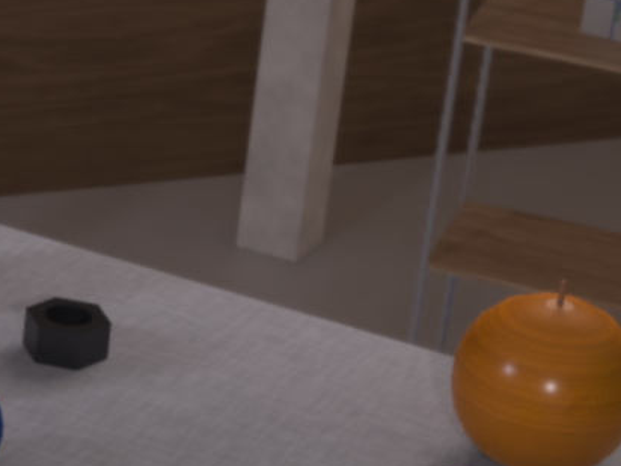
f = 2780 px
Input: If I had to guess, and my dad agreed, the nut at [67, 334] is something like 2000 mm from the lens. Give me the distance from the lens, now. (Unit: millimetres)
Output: 1147
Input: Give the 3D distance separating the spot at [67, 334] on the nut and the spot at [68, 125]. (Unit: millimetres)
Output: 2542
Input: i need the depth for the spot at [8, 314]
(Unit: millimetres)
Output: 1195
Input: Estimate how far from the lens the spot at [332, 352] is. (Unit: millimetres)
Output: 1202
